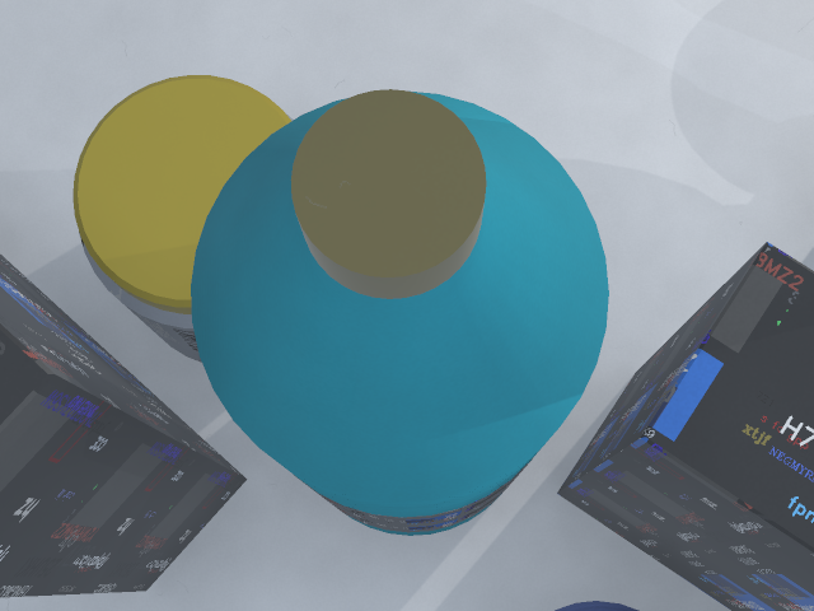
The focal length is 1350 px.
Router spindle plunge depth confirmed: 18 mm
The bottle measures 86 mm across.
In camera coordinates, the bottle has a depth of 223 mm.
